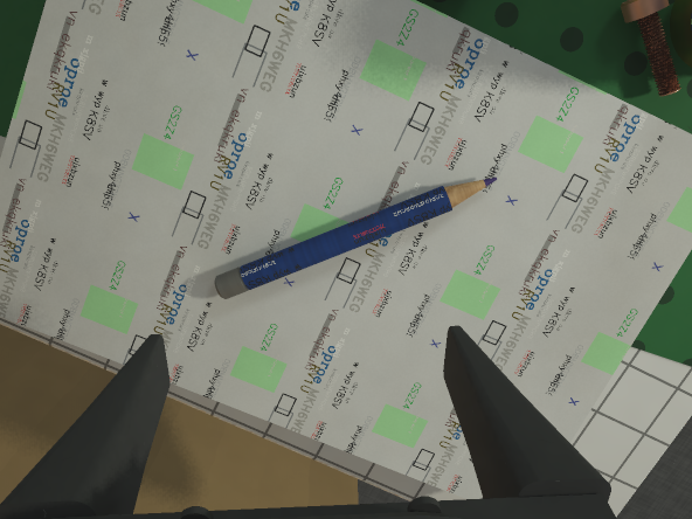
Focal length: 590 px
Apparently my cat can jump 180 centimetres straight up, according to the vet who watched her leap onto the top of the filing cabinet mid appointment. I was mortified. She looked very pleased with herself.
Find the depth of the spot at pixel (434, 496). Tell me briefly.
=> The camera is separated from the spot at pixel (434, 496) by 29.3 centimetres.
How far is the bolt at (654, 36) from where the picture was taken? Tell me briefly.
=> The range from the camera to the bolt at (654, 36) is 22.4 centimetres.
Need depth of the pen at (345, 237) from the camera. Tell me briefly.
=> The distance between the lens and the pen at (345, 237) is 21.5 centimetres.
